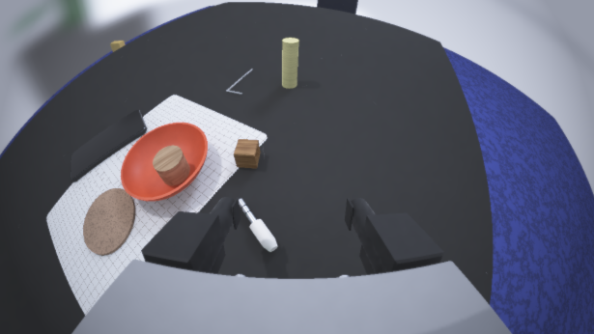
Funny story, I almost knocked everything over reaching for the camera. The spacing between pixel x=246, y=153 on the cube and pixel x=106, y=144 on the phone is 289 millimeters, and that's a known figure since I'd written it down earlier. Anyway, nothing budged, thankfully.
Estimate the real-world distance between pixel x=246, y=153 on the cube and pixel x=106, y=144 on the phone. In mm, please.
289
